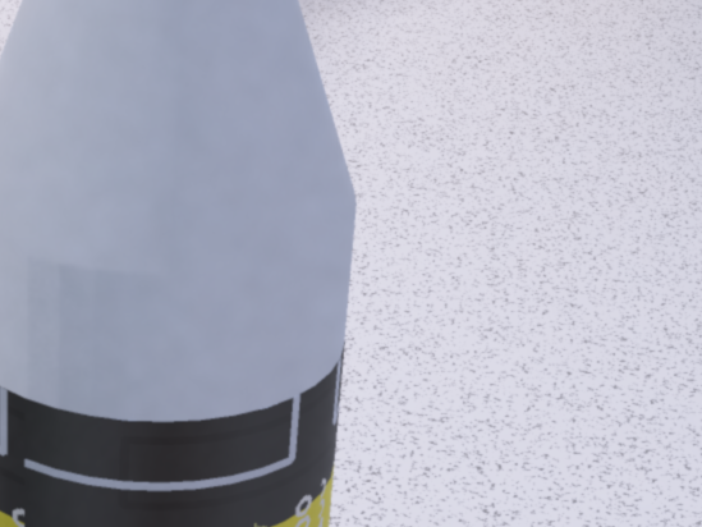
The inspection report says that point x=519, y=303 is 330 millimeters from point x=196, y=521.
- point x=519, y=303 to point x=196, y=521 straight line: 330 millimeters
